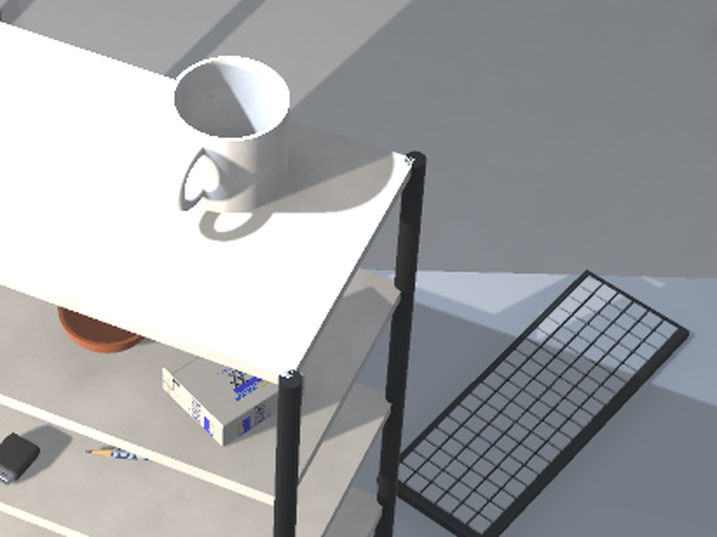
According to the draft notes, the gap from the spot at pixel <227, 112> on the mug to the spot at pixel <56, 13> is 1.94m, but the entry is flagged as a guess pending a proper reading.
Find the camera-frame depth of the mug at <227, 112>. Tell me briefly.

Maybe 2.04m.

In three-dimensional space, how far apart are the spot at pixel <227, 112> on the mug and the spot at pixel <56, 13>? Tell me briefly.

I get 2.3m.

